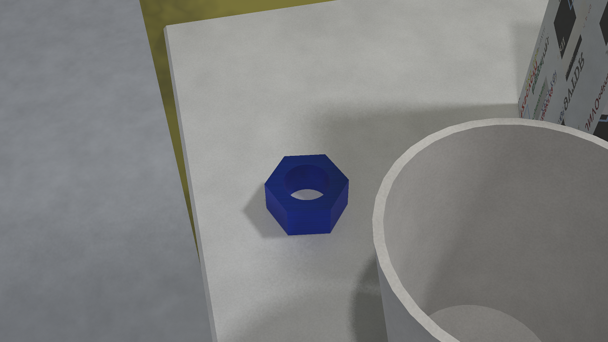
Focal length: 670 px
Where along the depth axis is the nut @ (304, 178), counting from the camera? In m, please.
roughly 0.306 m
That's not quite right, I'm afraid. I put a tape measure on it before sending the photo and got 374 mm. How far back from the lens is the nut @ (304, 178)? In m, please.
0.374 m
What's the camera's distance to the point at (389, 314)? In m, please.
roughly 0.232 m
